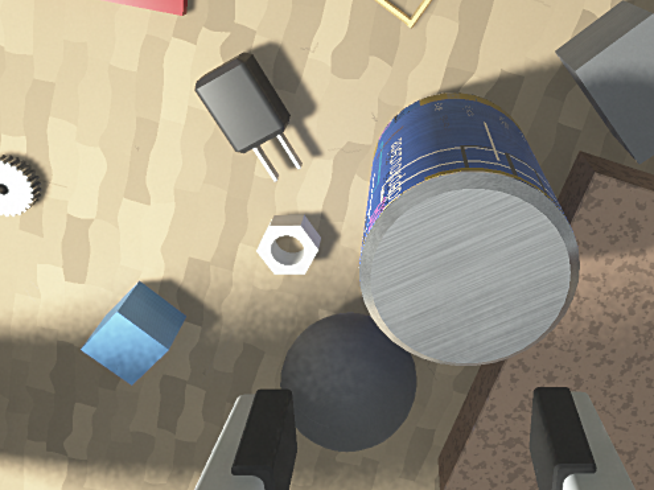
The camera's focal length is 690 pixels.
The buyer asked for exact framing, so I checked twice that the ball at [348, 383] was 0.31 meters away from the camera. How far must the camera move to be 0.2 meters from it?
It works out to 0.11 meters.

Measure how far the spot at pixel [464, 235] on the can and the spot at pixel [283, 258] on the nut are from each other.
Straight line: 0.143 meters.

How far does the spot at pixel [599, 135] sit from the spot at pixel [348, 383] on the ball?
Straight line: 0.161 meters.

